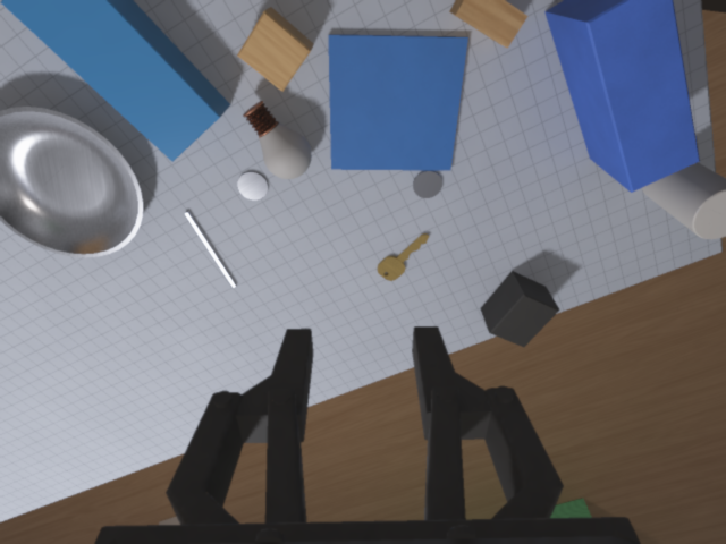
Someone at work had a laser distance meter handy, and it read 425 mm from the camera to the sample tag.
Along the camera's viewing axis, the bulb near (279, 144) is 297 mm out.
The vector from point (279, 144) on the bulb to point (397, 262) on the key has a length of 139 mm.
